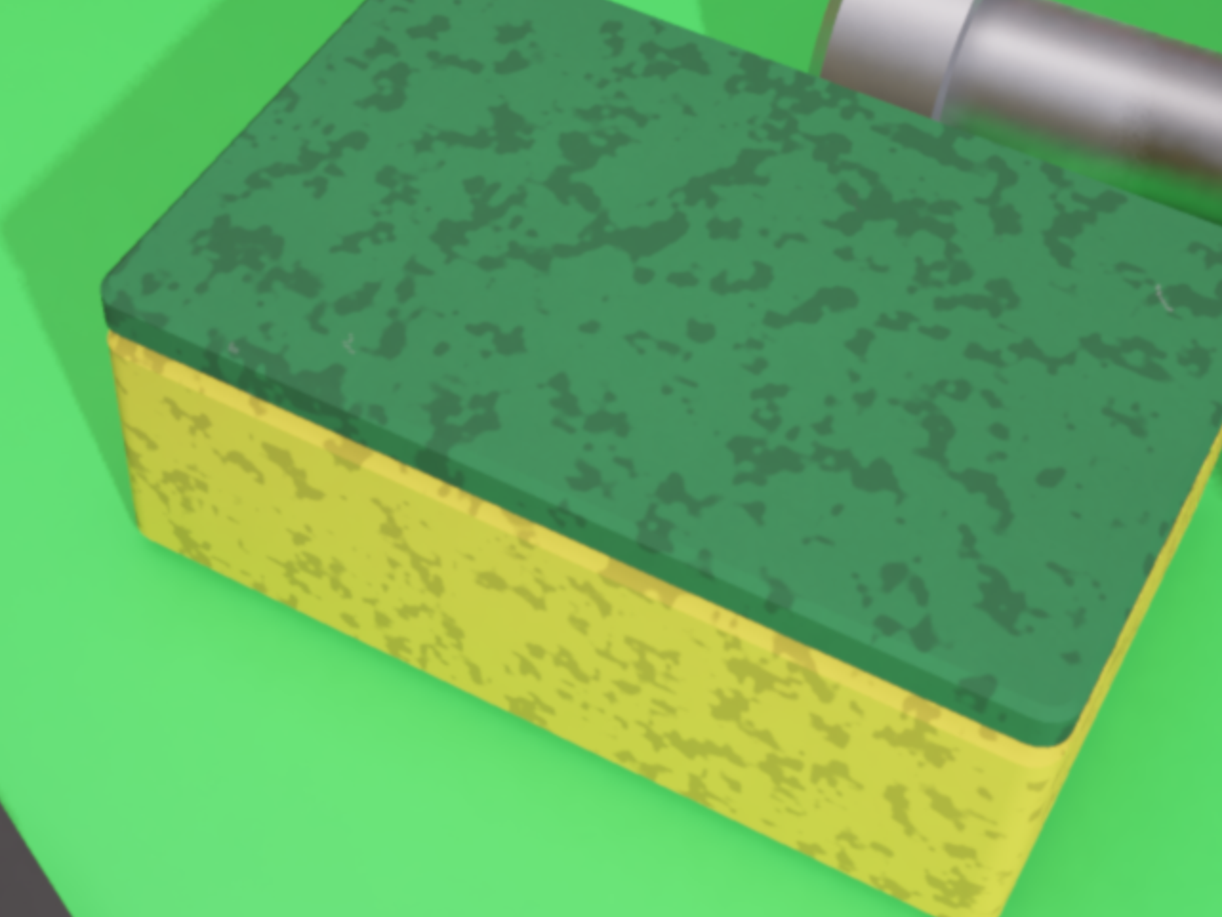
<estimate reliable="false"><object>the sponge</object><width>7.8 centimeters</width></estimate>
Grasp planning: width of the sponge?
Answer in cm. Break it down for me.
Distance ≈ 22.1 cm
Opposite edges: (218, 156), (1148, 602)
Size in pixels = √((1148 − 218)² + (602 − 156)²) = 1031 px
Focal length ≈ 2290 px
True size = distance × size in pixels / focal length = 22.1 × 1031 / 2290 = 9.9 cm
